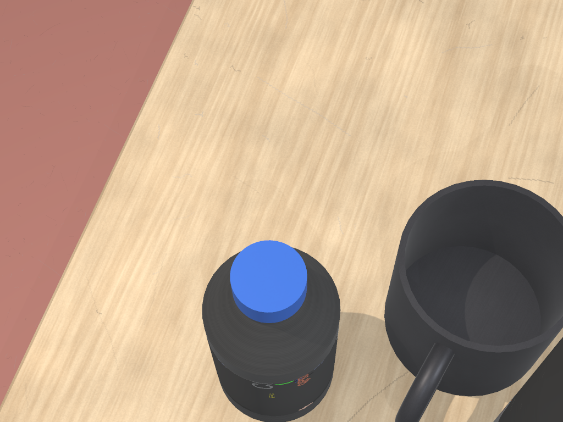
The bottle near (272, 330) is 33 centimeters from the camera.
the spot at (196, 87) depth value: 48 centimeters.
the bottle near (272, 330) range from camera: 33 centimeters.
